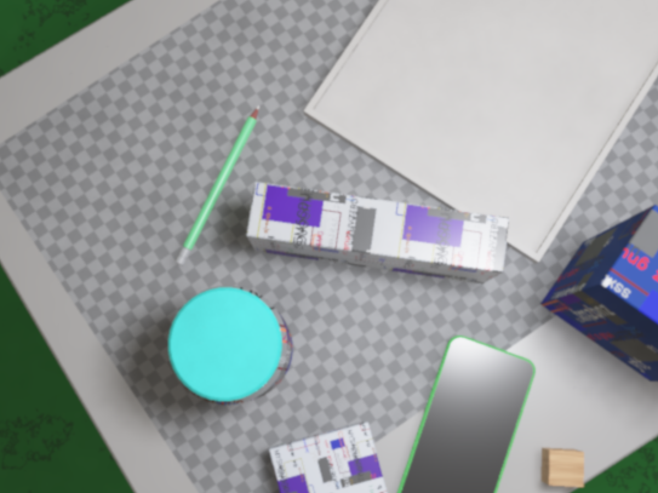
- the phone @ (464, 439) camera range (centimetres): 67
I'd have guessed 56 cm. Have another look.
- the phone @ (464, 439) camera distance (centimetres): 67
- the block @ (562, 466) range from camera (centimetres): 65.1
